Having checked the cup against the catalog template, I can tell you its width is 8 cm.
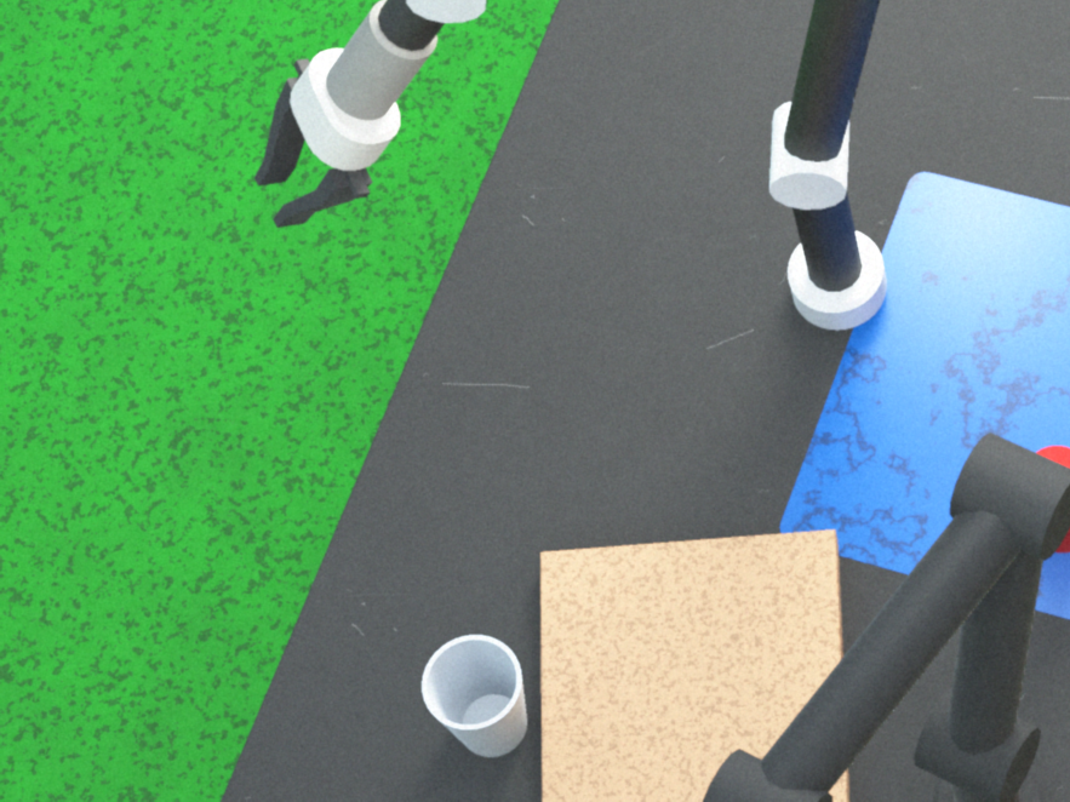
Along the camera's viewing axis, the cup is 255 cm out.
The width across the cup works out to 8 cm.
